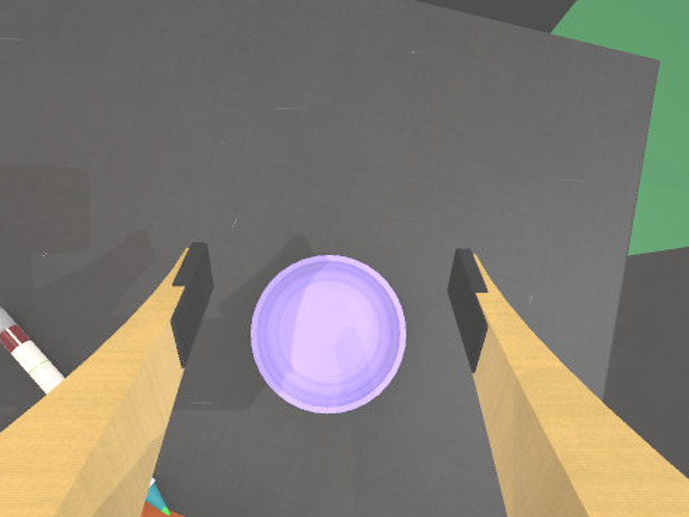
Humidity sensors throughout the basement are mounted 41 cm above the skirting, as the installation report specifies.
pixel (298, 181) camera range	26 cm.
